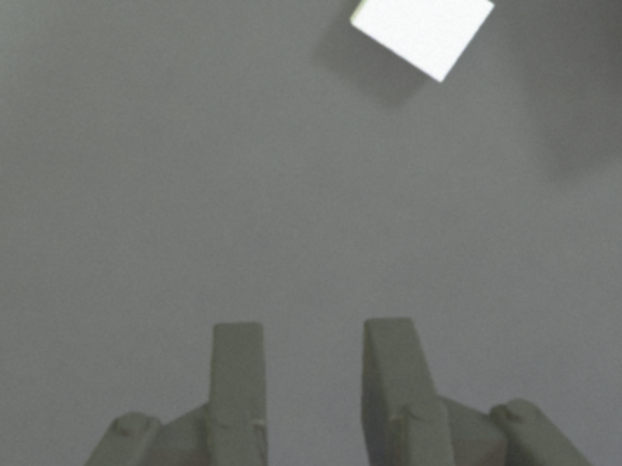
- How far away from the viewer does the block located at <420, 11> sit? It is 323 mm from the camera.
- 323 mm
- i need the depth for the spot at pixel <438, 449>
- approx. 128 mm
